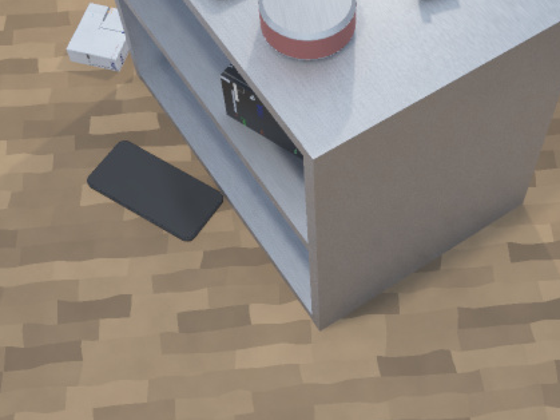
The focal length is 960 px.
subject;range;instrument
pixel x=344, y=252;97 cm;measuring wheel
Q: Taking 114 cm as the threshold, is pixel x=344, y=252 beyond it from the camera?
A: No.
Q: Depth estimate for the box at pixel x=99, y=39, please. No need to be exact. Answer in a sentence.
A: The depth is 130 cm.
